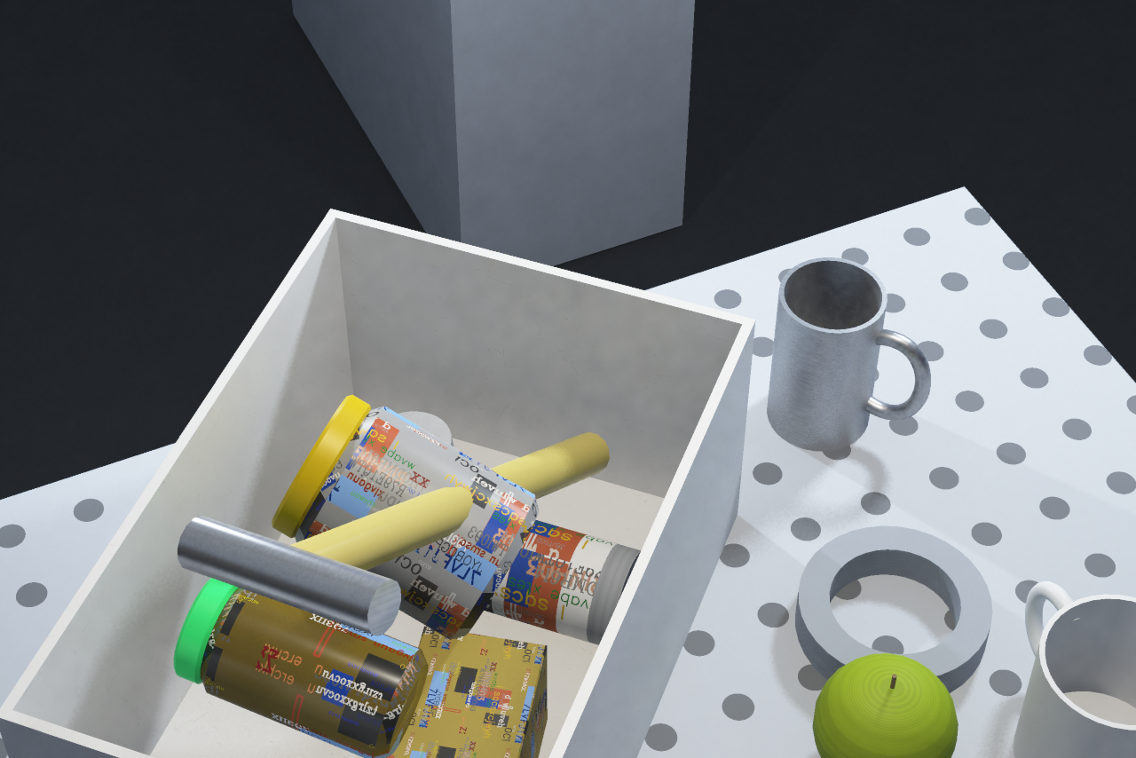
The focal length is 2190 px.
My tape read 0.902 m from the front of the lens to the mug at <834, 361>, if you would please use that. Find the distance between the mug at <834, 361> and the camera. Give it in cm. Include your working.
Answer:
Distance = 90.2 cm (your figure)
There's nothing to calculate: the depth is 90.2 cm.
